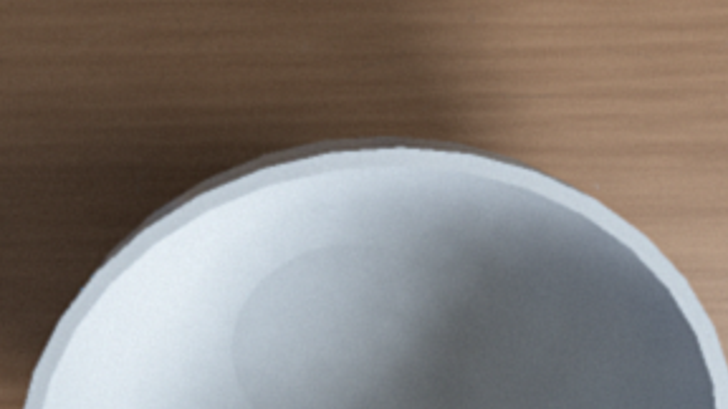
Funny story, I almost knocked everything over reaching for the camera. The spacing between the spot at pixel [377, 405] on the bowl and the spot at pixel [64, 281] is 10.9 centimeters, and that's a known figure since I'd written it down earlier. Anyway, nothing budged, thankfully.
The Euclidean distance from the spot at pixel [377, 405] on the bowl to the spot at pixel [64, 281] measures 10.9 centimeters.
